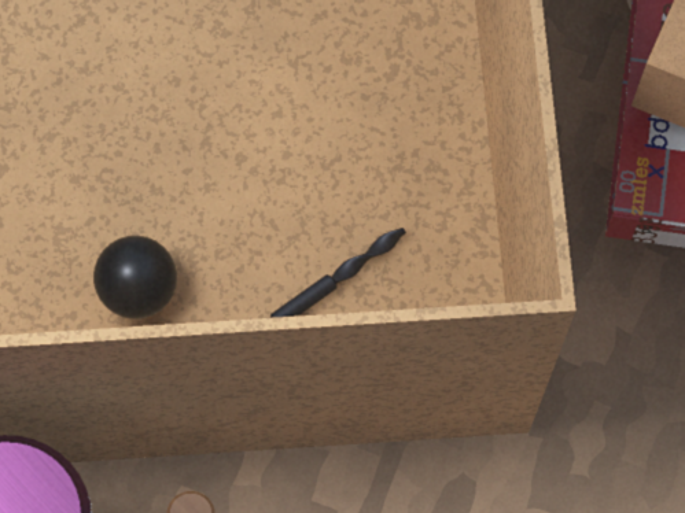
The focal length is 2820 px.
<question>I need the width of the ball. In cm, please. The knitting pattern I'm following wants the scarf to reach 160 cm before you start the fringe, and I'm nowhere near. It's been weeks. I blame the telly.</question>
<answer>The width of the ball is 3.5 cm.</answer>
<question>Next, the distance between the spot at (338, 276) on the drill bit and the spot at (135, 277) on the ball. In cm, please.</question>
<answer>As the crow flies, the spot at (338, 276) on the drill bit to the spot at (135, 277) on the ball is 9.2 cm.</answer>
